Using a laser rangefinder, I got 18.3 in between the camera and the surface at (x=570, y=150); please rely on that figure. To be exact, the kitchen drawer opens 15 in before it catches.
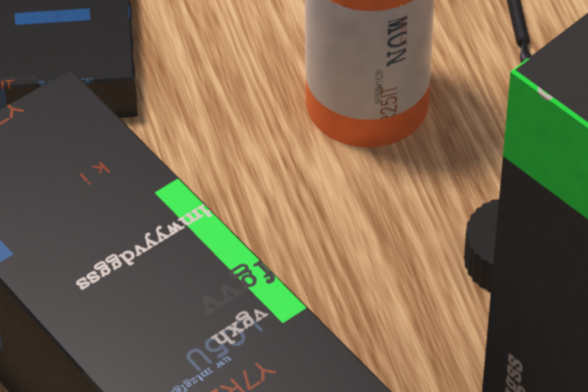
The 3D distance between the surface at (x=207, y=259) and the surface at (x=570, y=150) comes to 4.1 in.
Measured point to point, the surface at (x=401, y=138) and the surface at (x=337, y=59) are 1.3 in apart.
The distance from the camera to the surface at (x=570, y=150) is 18.3 in.
